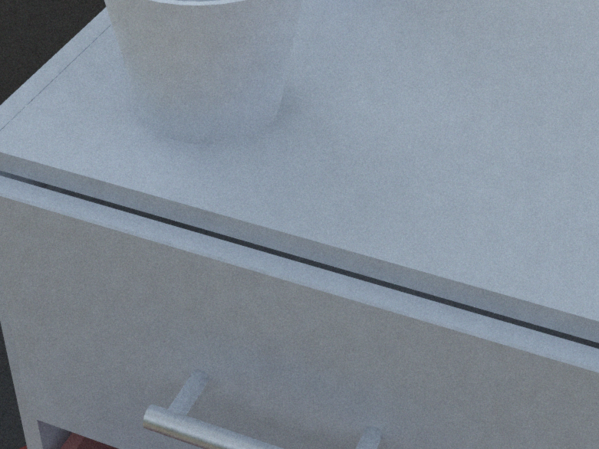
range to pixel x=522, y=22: 60.9 cm
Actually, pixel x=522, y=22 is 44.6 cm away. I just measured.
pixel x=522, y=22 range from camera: 44.6 cm
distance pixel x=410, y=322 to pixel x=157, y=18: 11.3 cm
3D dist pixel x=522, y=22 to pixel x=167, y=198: 15.9 cm
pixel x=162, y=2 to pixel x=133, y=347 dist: 11.9 cm
